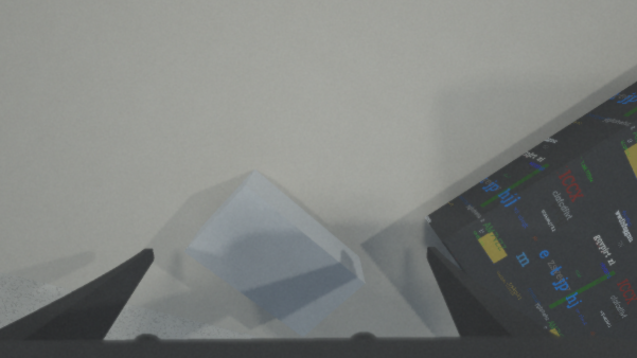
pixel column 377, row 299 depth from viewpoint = 16 centimeters
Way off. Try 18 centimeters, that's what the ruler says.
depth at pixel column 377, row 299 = 18 centimeters
